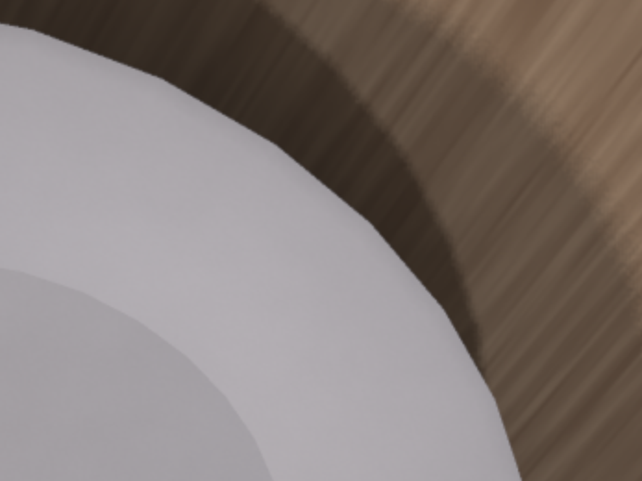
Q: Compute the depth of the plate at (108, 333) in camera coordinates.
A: About 0.162 m.
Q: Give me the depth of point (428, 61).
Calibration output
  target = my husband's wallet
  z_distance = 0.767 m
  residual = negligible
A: About 0.147 m.
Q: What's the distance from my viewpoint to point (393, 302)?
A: About 0.14 m.
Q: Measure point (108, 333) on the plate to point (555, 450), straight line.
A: About 0.083 m.
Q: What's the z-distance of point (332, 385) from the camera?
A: About 0.155 m.
